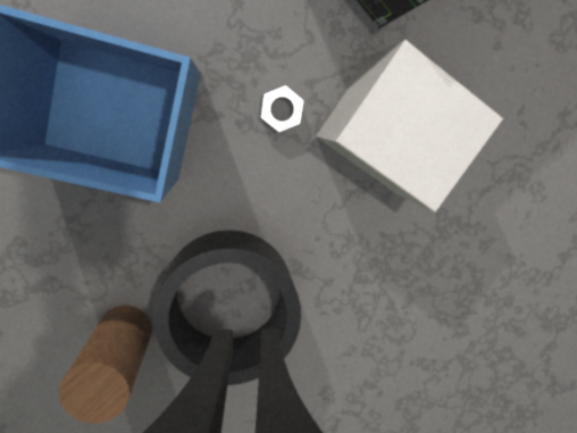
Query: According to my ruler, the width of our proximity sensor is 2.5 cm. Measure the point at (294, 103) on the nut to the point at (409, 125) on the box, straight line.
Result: 8 cm
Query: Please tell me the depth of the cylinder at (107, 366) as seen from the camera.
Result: 25.9 cm
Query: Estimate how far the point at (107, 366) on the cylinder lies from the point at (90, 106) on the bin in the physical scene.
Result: 16.4 cm
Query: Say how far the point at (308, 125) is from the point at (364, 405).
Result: 23.1 cm
